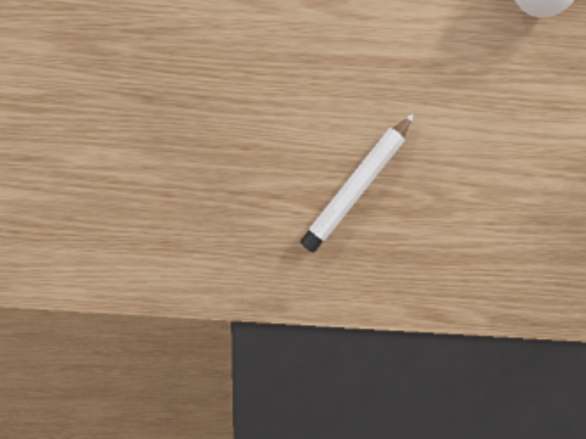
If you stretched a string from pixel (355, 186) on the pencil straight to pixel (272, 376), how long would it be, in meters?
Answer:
0.115 metres.
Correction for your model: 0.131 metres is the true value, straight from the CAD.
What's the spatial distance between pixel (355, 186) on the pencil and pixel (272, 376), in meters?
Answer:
0.131 metres.
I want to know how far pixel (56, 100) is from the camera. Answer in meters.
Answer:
0.412 metres.
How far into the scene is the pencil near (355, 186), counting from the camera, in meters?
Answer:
0.39 metres.
